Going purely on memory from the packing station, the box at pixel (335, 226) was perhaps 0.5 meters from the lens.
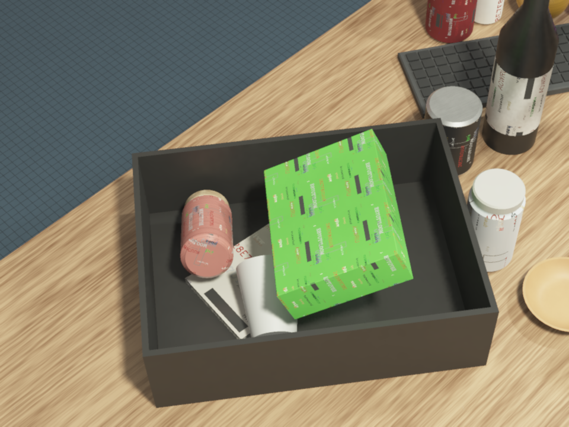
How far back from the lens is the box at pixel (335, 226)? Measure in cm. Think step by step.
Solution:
Real span ≈ 15.4 cm
Edges: (271, 245), (396, 202)
Apparent span = sqrt((396 - 271)^2 + (245 - 202)^2) = 132 px
Focal length ≈ 1060 px
Depth = focal length * real span / apparent span = 1060 * 15.4 / 132 = 123.7 cm
